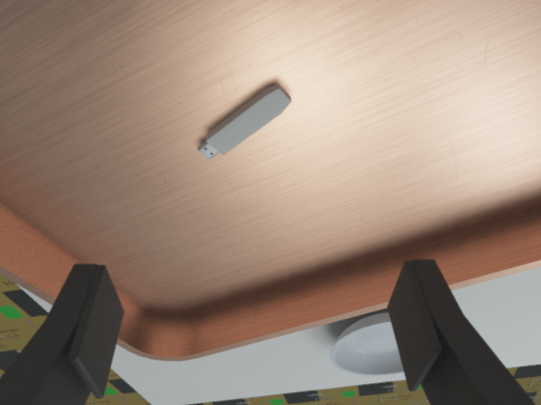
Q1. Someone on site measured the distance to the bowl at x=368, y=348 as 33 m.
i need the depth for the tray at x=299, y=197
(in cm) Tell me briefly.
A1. 21.6 centimetres.

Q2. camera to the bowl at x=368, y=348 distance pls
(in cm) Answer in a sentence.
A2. I think there's been a mix-up: it looks like 33.4 centimetres, not 33 m.

